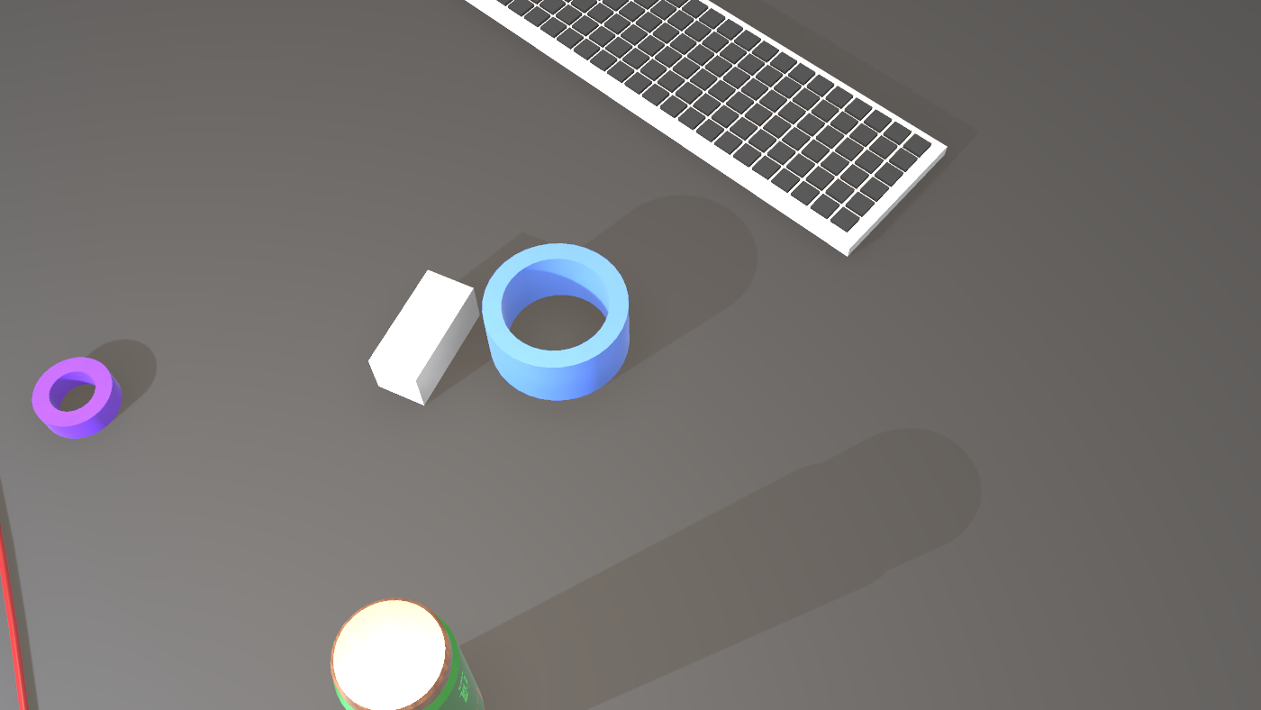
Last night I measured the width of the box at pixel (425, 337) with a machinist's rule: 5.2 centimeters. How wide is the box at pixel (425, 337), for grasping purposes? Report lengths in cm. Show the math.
True size ~ 5.2 cm, as given
Answer: 5.2 cm
